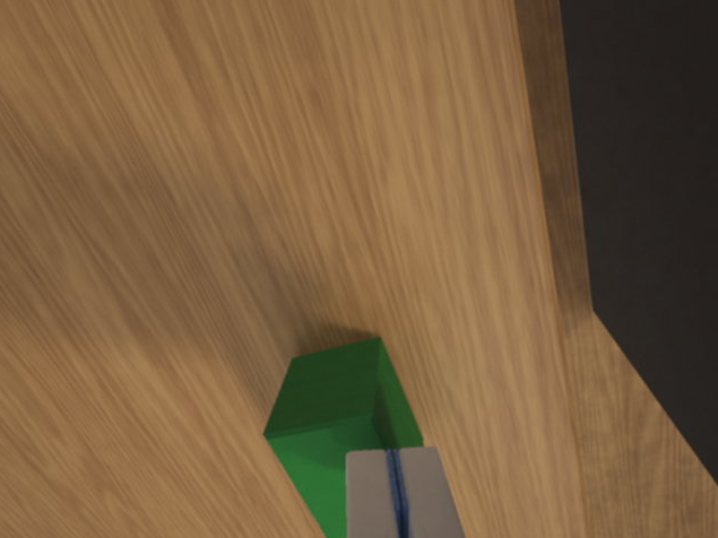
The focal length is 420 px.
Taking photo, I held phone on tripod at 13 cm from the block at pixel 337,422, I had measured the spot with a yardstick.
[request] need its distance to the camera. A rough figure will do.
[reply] 13 cm
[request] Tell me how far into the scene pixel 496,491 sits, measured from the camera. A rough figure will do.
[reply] ~19 cm
